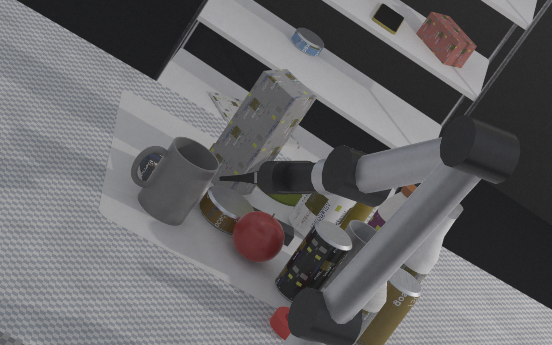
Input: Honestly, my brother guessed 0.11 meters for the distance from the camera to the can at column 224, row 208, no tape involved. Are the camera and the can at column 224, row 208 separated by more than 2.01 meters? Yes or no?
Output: Yes
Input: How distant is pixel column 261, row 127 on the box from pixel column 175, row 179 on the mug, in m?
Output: 0.23 meters
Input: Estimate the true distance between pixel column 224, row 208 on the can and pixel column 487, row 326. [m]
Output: 0.55 meters
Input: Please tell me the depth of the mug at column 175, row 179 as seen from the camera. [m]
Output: 2.91 meters
